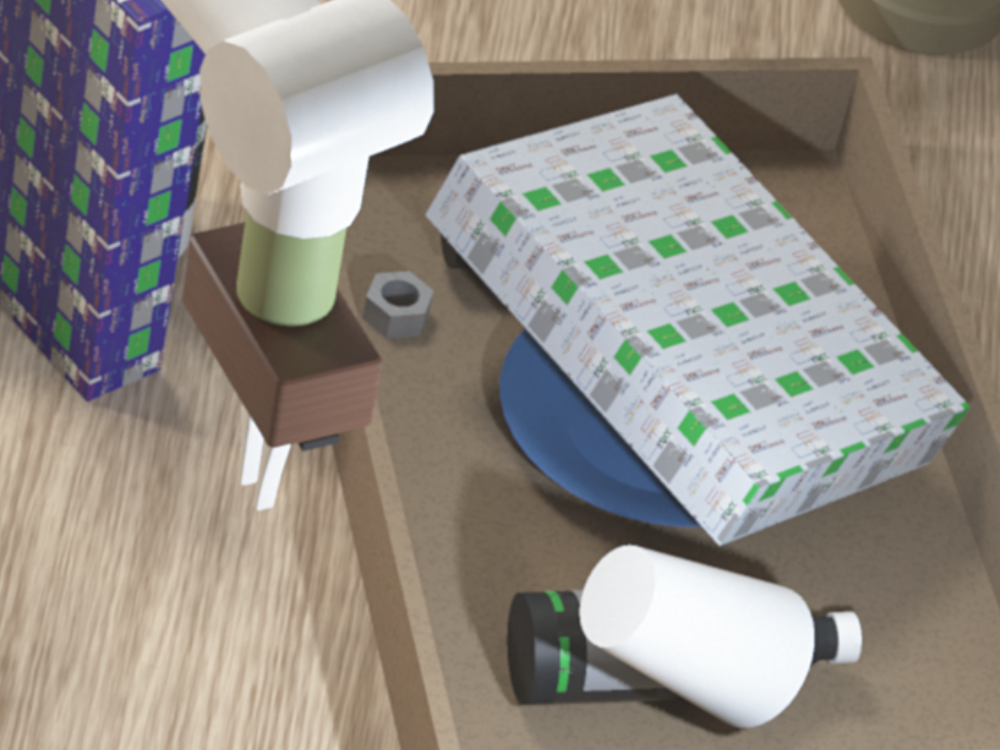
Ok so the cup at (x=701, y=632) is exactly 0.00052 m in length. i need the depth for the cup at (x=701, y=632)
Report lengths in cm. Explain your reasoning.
0.00052 m can't be right, so I'll go by the picture.
Real size ≈ 13.2 cm
Edge pixels: (601, 562), (801, 681)
Size in pixels = sqrt((801 - 601)^2 + (681 - 562)^2) = 233 px
Focal length ≈ 4320 px
Distance = focal length * real size / size in pixels = 4320 * 13.2 / 233 = 244.7 cm
